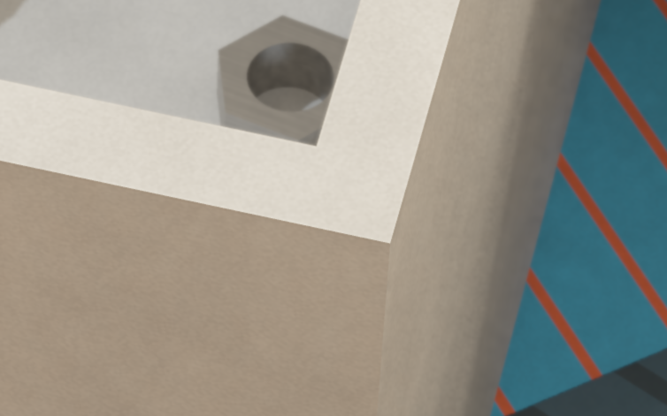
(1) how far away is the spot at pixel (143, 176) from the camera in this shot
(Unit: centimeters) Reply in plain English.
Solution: Maybe 68.3 cm.
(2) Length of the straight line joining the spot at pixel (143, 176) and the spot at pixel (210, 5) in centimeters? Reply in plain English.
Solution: About 29.7 cm.
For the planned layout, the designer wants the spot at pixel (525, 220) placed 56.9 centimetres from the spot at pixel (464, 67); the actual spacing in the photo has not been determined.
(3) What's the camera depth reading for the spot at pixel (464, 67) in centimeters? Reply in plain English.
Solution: The spot at pixel (464, 67) sits about 73.2 cm away.
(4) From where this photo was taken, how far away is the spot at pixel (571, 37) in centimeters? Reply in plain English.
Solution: Roughly 93.1 cm from the viewpoint.
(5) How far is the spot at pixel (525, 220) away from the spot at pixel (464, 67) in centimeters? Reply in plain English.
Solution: Somewhere around 18.2 cm.
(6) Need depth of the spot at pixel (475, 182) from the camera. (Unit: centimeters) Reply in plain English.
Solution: Around 79.1 cm.
